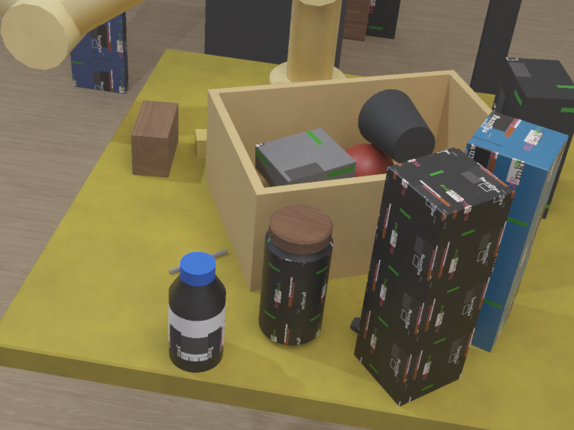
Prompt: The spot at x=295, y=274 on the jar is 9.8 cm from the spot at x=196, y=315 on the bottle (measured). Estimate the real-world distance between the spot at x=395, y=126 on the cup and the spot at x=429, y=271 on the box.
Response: 29.1 cm.

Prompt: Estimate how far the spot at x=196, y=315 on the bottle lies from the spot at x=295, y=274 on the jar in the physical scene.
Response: 9.8 cm.

